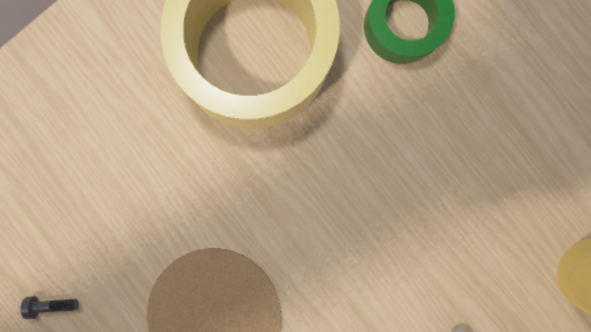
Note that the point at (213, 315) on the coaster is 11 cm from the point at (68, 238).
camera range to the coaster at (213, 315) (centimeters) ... 29.2
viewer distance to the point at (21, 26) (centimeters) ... 71.3
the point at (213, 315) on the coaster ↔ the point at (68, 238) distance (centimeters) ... 11
